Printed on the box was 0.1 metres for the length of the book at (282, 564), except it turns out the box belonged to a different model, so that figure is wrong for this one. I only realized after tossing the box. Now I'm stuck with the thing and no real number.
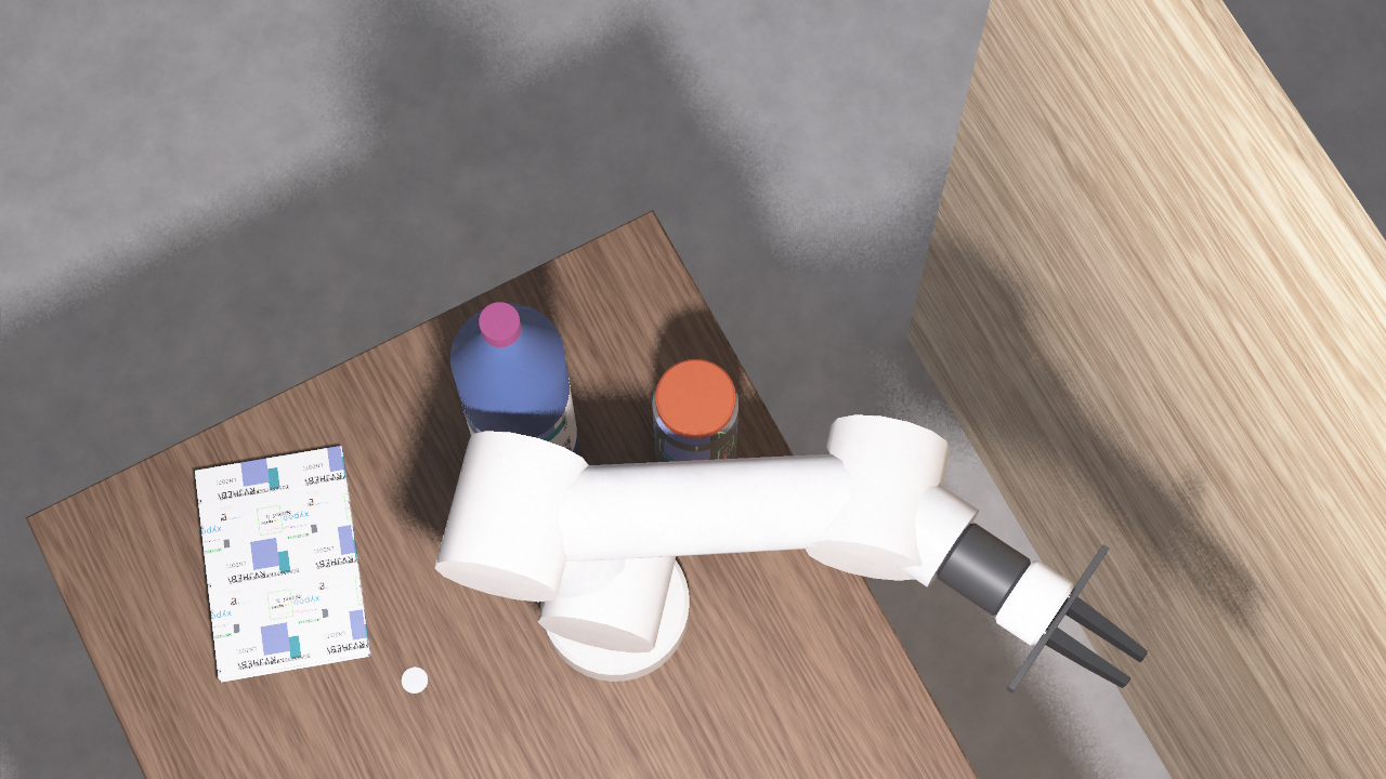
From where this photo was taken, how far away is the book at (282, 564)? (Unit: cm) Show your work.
True size ~ 18.5 cm
Edges: (266, 459), (295, 669)
Size in pixels = sqrt((295 - 266)**2 + (669 - 459)**2) = 212 px
Focal length ~ 2330 px
Distance from the camera = focal length * true size / size in pixels = 2330 * 18.5 / 212 = 203.3 cm
